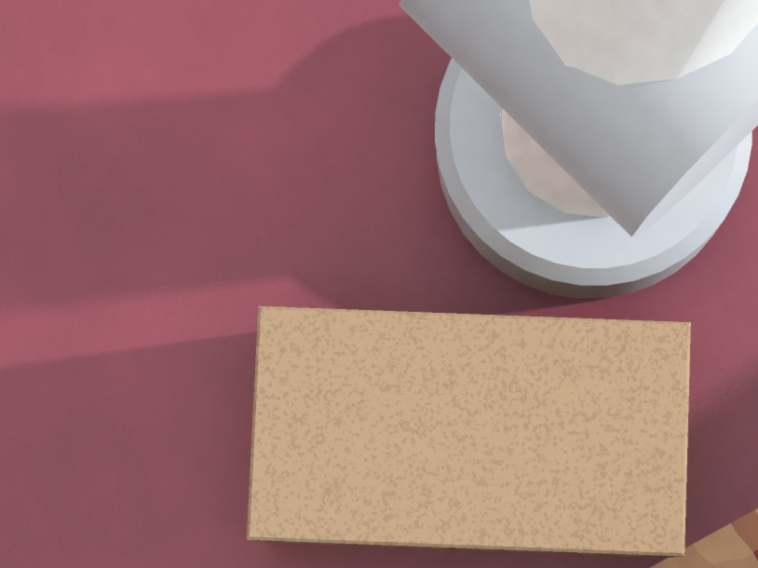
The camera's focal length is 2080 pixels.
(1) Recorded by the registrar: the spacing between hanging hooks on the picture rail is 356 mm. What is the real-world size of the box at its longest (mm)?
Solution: Probably 109 mm.
